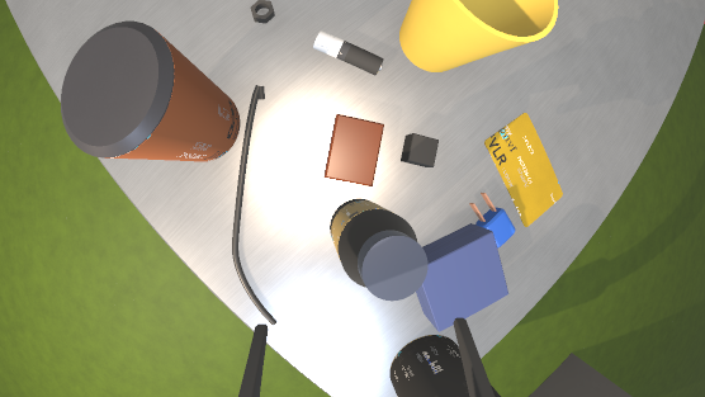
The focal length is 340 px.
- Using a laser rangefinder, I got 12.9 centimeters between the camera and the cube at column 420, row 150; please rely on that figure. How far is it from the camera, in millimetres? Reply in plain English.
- The camera depth at the cube at column 420, row 150 is 129 millimeters.
